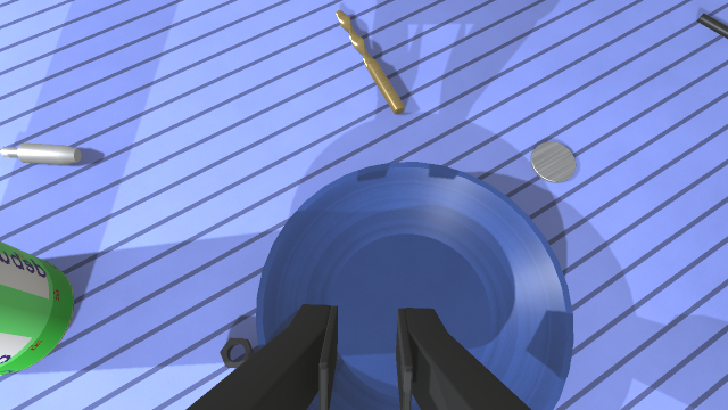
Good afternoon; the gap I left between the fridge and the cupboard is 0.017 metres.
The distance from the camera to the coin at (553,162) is 0.263 metres.
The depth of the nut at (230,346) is 0.217 metres.
